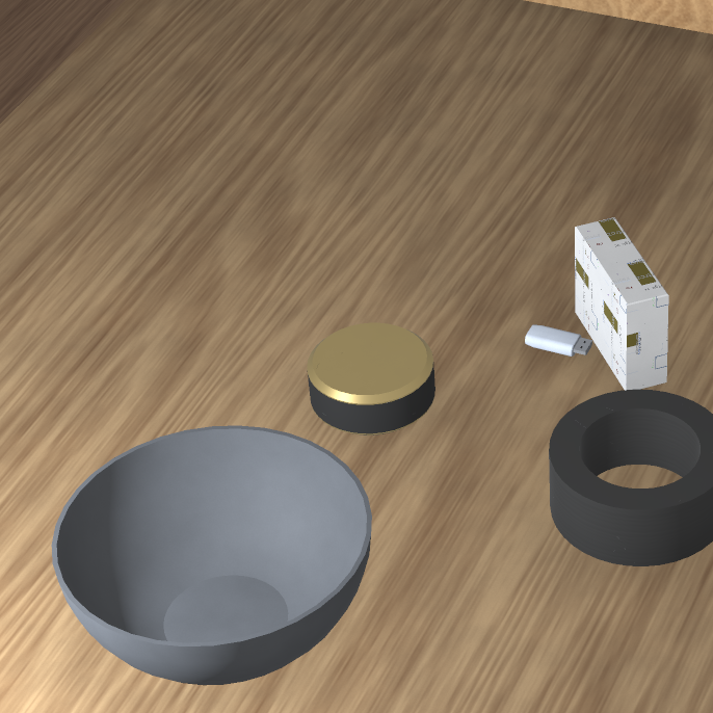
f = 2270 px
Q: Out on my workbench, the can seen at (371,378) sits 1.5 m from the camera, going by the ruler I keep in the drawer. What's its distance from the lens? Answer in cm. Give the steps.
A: Depth ≈ 150.0 cm (your figure)
So the depth is 150.0 cm.
